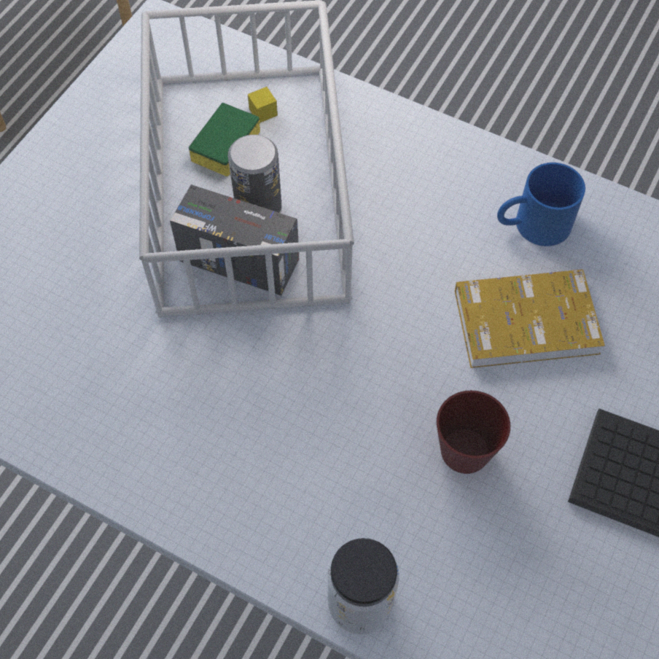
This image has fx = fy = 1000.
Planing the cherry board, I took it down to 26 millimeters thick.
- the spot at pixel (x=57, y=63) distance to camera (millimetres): 2525
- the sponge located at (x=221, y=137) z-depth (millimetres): 1438
